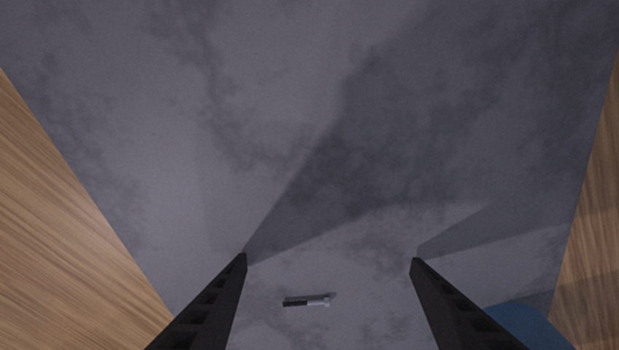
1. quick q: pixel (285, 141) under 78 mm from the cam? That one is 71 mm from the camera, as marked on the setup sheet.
yes
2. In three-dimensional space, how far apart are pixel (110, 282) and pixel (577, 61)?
163 mm
